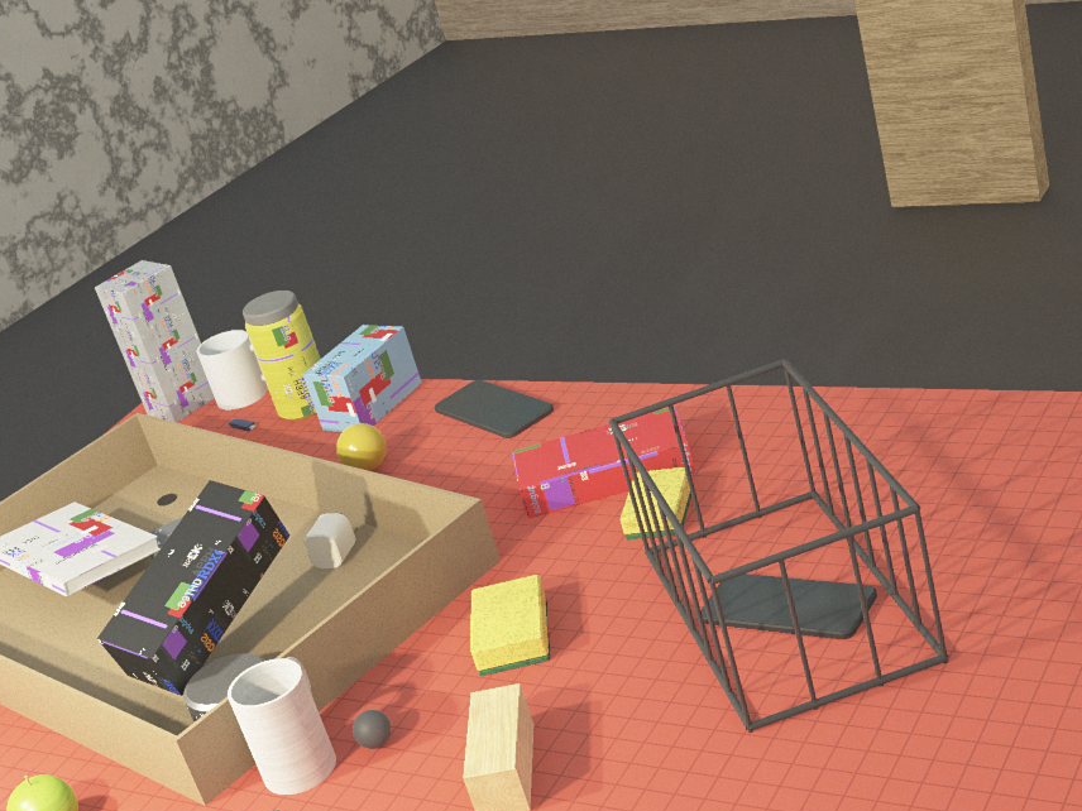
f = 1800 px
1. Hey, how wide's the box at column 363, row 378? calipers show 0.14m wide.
0.14m
